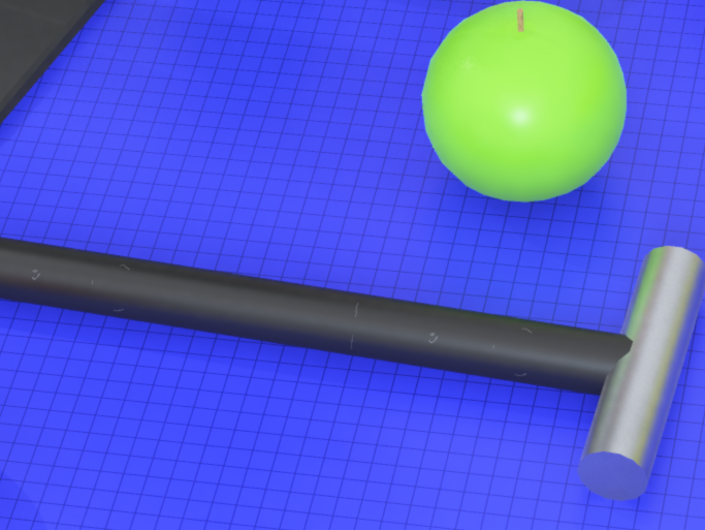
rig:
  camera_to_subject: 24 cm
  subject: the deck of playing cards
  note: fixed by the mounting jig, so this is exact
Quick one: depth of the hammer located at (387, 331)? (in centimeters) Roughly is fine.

125

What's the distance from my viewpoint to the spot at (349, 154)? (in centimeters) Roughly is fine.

135

